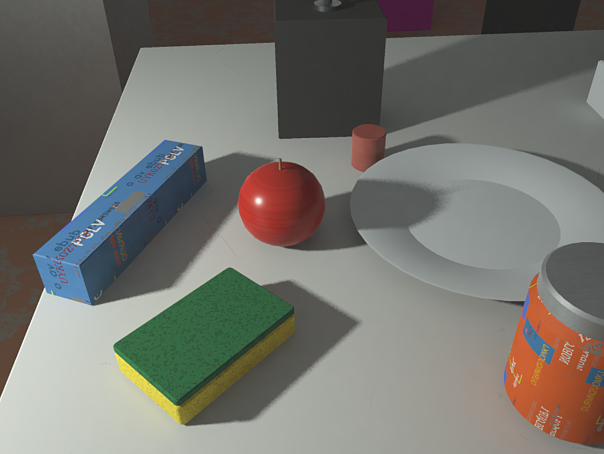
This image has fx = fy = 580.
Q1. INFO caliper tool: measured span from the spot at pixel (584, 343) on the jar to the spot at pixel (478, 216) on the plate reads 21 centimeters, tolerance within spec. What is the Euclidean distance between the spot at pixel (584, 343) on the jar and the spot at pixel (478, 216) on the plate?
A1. From what you told me, 21 centimeters.

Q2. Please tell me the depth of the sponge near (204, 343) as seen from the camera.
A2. Depth: 34.1 centimeters.

